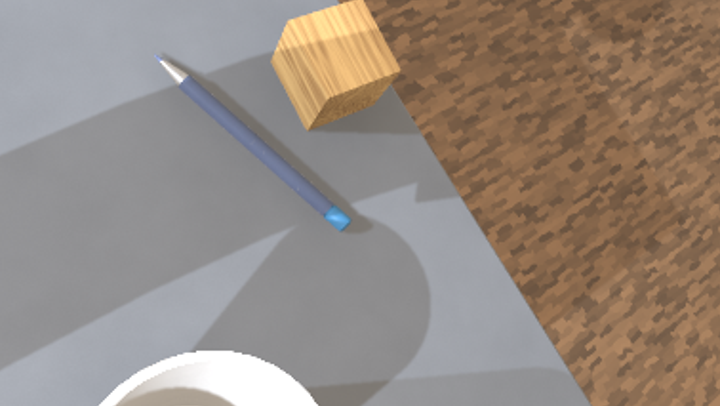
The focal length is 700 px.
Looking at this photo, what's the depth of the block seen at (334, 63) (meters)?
Roughly 0.314 m

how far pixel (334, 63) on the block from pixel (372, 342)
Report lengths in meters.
Roughly 0.129 m

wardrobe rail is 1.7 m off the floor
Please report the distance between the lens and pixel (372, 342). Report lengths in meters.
Roughly 0.325 m

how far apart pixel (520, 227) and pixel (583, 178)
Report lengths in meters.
Roughly 0.199 m

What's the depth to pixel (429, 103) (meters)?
Roughly 1.37 m

